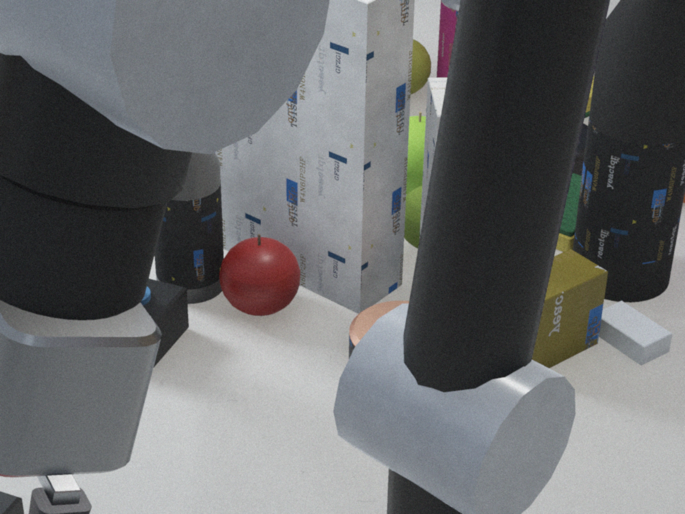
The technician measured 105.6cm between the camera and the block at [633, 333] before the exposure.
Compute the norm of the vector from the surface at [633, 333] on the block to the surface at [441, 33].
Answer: About 47.1cm
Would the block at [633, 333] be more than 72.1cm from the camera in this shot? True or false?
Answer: True
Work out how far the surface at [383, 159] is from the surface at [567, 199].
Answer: About 23.9cm
